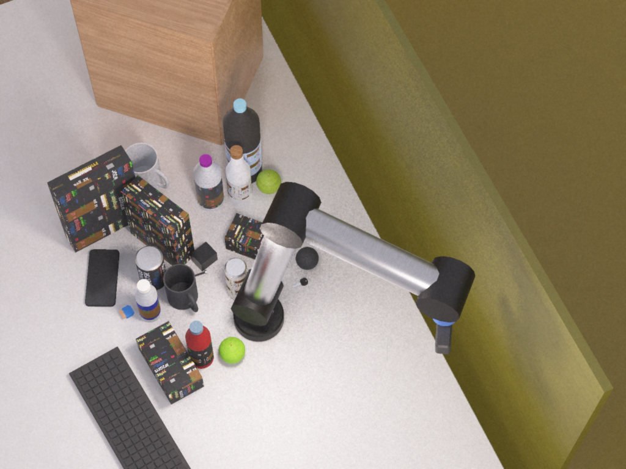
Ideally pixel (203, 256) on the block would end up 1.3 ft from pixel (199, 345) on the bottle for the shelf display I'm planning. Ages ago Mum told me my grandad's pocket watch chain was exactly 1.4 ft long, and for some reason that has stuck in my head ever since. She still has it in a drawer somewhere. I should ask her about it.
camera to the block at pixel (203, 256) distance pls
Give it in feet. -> 10.7 ft
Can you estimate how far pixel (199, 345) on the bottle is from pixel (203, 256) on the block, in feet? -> 0.9 ft
